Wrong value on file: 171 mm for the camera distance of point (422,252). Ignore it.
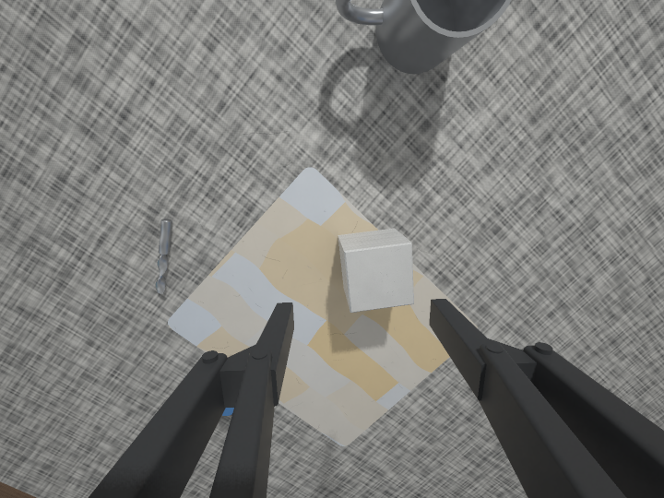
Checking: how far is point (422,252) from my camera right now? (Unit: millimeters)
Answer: 307 mm
